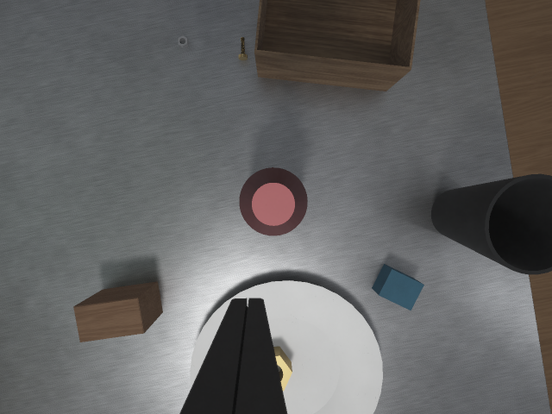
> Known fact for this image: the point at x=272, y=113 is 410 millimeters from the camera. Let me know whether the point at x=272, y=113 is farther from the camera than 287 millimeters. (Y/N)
Y.
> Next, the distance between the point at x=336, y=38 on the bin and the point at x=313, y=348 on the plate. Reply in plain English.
405 millimeters
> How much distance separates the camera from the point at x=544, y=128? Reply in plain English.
The camera is 1214 millimeters from the point at x=544, y=128.
